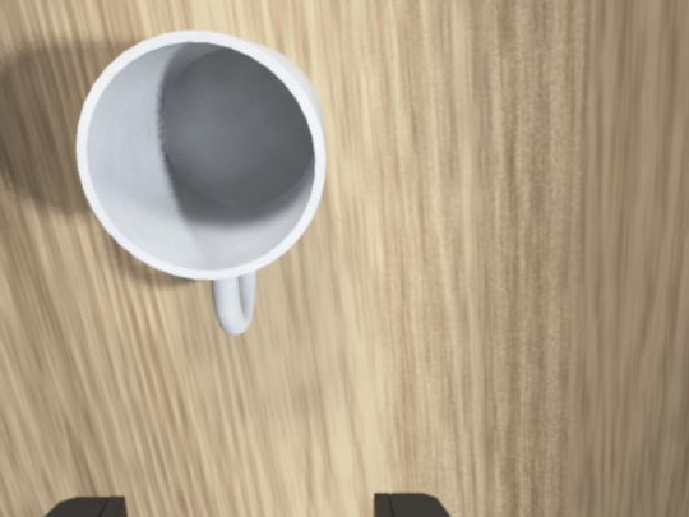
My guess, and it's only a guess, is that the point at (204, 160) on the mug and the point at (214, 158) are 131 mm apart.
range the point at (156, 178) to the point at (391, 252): 117 mm
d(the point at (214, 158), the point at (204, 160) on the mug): 5 mm
